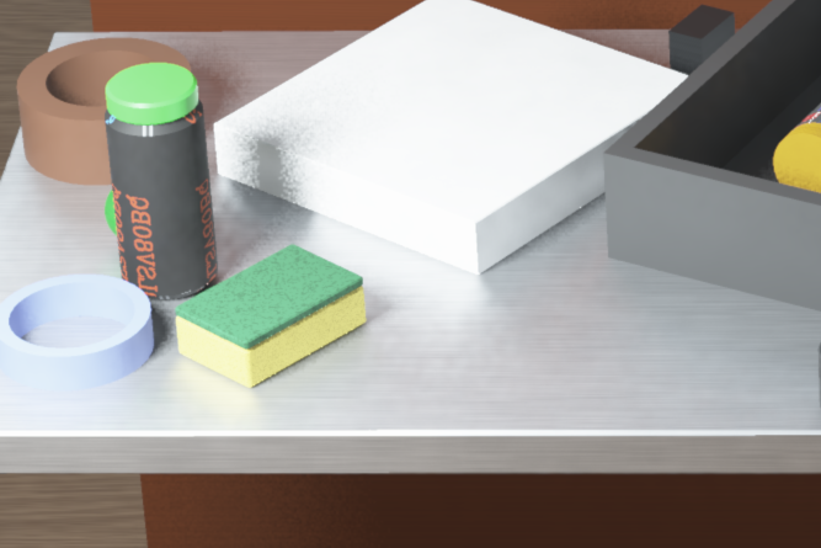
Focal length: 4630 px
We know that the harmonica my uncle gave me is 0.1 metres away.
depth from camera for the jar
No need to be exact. ~2.8 metres
